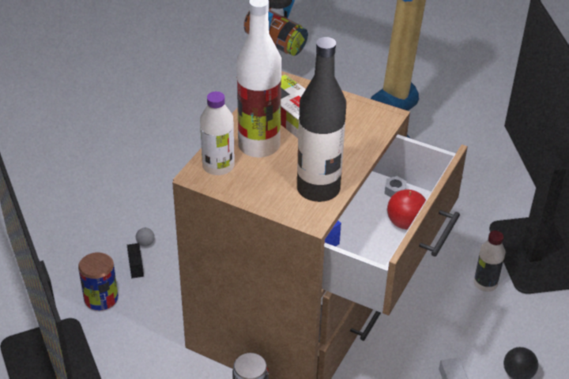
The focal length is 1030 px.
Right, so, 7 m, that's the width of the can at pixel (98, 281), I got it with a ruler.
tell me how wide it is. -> About 7 centimetres, going by the photo. Is 7 m a typo?
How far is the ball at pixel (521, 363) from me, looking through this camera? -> 200 centimetres
